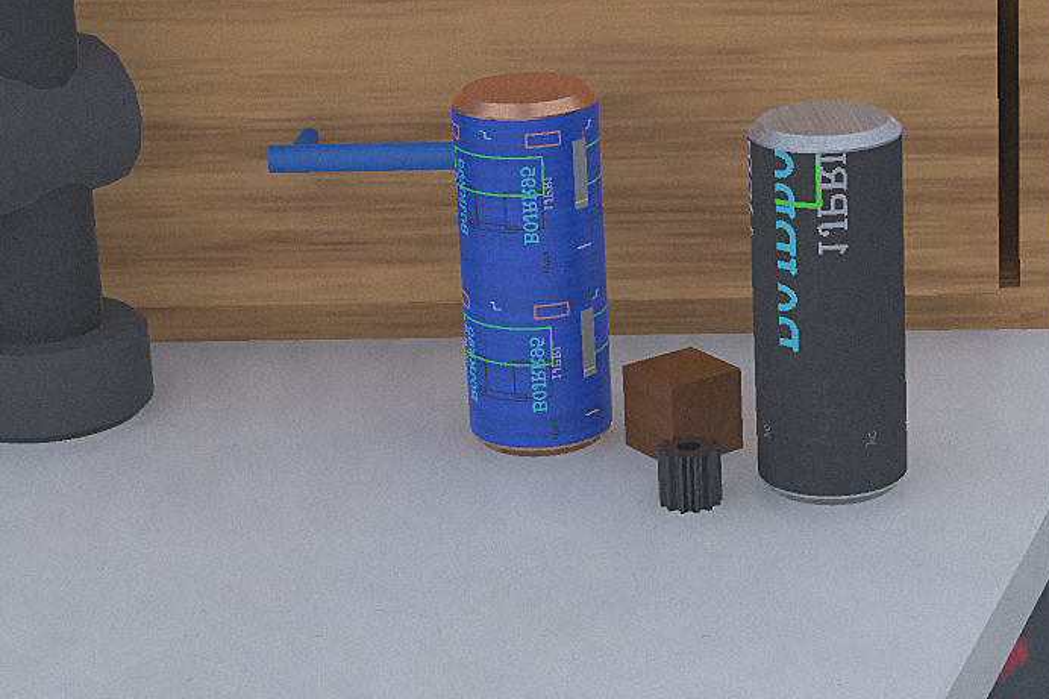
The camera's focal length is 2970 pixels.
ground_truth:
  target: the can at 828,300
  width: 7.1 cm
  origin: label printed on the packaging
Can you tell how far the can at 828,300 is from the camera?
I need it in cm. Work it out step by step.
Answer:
Physical size ≈ 7.1 cm, as given
Endpoints: (754, 305), (904, 300)
Size in pixels = √((904 − 754)² + (305 − 300)²) = 150 px
Depth = focal length × physical size / size in pixels = 2970 × 7.1 / 150 = 140.6 cm
